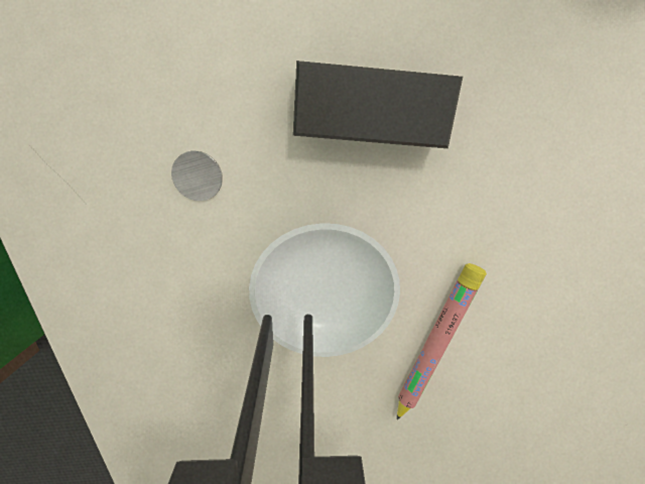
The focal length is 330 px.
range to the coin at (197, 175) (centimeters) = 16.4
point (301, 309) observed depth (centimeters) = 18.9
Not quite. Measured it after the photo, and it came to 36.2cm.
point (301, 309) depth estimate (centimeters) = 36.2
